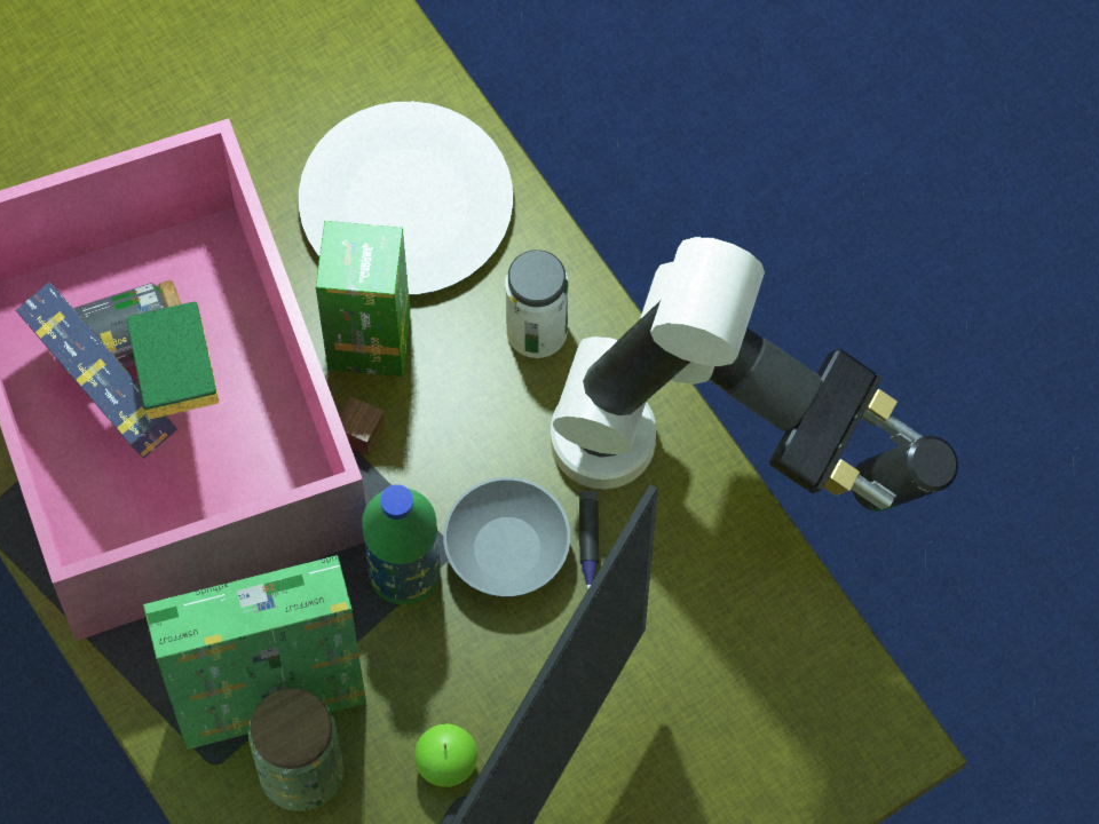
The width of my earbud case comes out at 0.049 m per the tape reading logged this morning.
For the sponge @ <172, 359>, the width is 0.07 m.
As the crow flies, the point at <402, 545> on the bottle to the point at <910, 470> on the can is 0.48 m.
